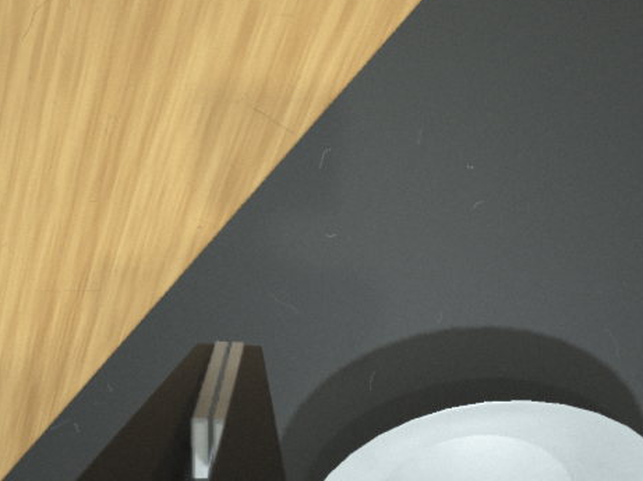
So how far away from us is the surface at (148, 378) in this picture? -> Approx. 22.4 centimeters
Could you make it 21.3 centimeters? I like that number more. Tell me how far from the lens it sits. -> Approx. 22.4 centimeters
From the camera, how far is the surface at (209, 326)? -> Approx. 21.4 centimeters
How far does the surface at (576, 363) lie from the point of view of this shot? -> Approx. 23.1 centimeters
